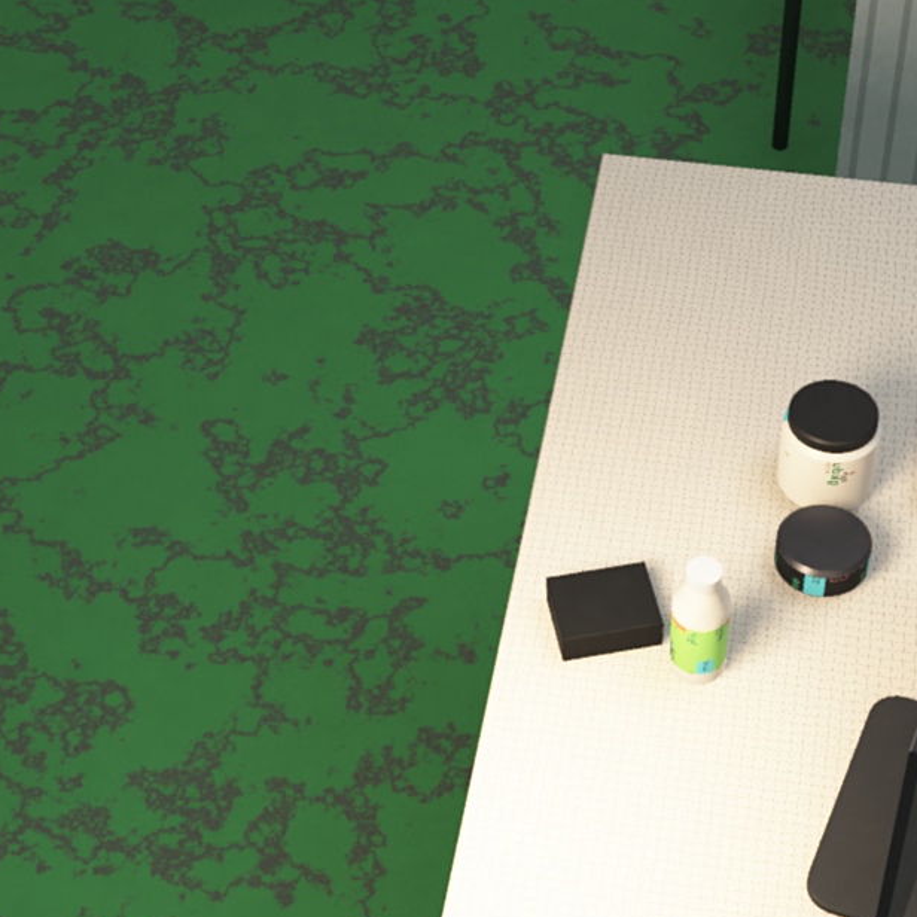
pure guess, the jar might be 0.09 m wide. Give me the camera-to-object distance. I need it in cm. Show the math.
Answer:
Actual span: about 8.5 cm
Edge pixels: (782, 439), (877, 449)
Span in pixels = sqrt((877 - 782)^2 + (449 - 439)^2) = 96 px
Focal length: about 2220 px
Depth = focal length * actual span / span in pixels = 2220 * 8.5 / 96 = 196.6 cm
